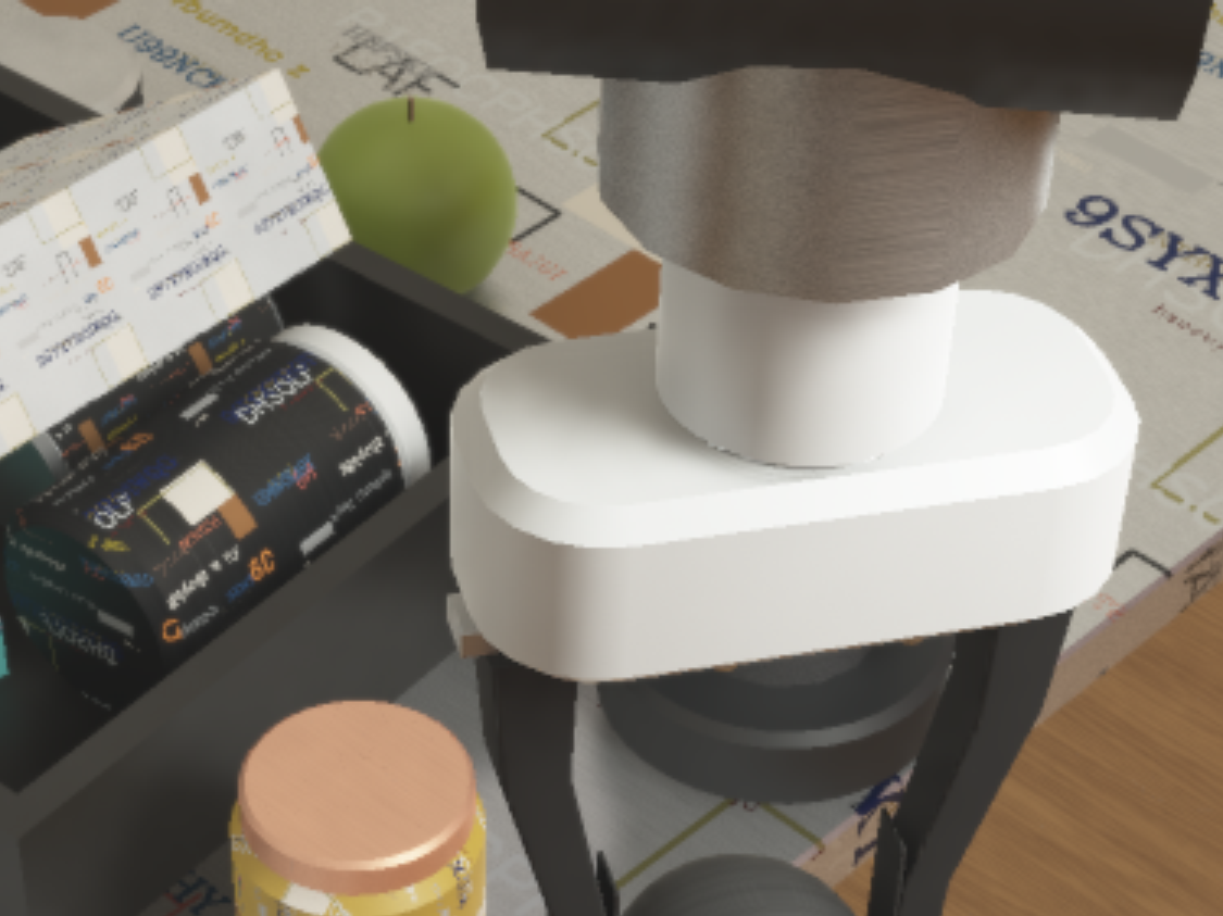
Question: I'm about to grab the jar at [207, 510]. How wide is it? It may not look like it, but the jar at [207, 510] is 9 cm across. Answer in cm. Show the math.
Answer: Real size ≈ 9.0 cm (as stated)
Answer: 9.0 cm
